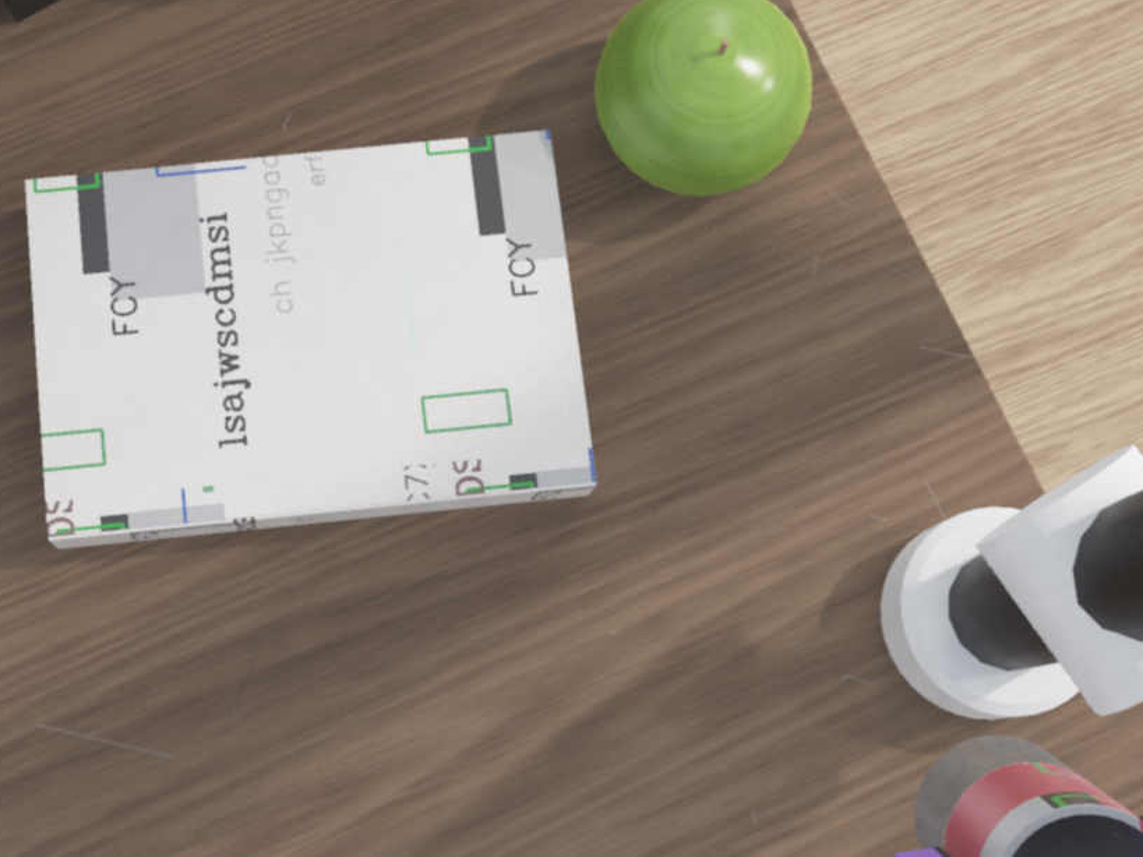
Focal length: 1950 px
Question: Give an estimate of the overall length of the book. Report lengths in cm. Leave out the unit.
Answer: 19.8

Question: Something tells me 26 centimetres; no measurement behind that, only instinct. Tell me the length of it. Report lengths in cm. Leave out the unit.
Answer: 19.8

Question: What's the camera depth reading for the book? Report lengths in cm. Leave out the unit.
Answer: 72

